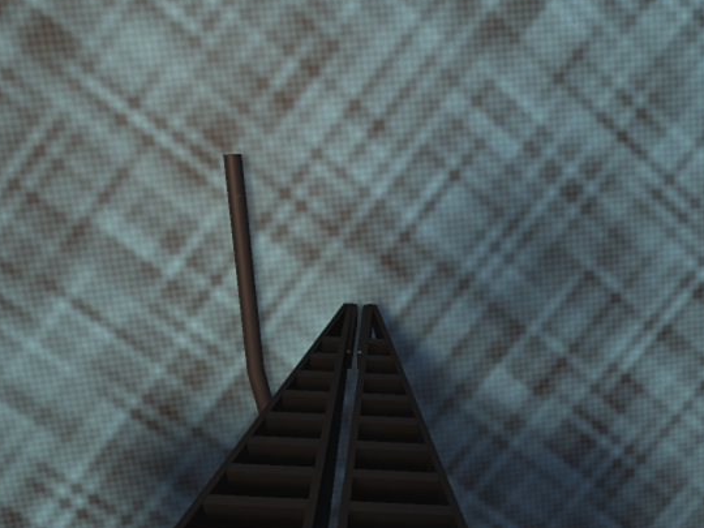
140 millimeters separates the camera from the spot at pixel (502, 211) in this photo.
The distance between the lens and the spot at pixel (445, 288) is 144 millimeters.
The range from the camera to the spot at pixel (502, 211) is 140 millimeters.
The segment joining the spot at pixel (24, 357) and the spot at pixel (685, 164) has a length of 196 millimeters.
